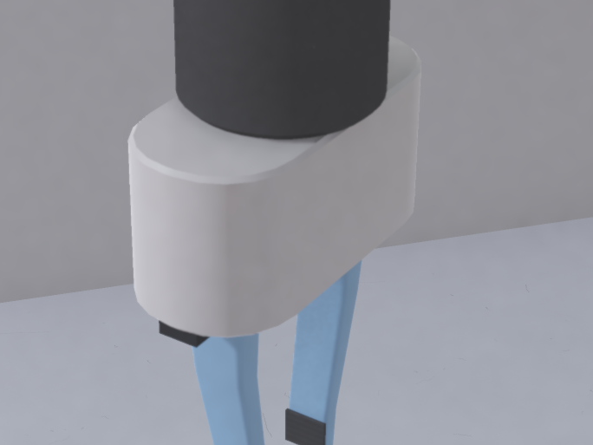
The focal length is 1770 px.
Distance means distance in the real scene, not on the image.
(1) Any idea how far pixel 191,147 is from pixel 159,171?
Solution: 1.6 centimetres
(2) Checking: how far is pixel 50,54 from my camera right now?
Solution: 108.4 centimetres
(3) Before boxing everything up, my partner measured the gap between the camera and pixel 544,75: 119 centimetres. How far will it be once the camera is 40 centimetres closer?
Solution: 79 centimetres
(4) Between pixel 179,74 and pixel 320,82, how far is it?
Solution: 5.1 centimetres
